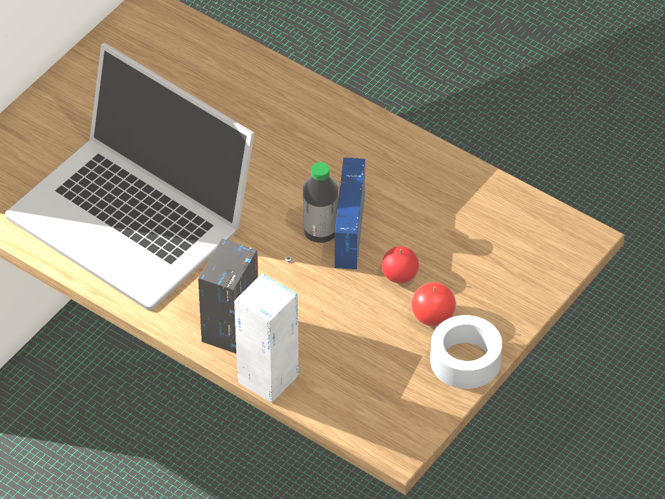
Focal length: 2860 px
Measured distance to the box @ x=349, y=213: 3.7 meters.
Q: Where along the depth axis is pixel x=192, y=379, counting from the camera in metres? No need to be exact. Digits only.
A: 4.2
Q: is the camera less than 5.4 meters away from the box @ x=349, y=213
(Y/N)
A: Y
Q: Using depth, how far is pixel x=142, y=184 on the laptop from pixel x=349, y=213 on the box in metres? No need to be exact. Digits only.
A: 0.3
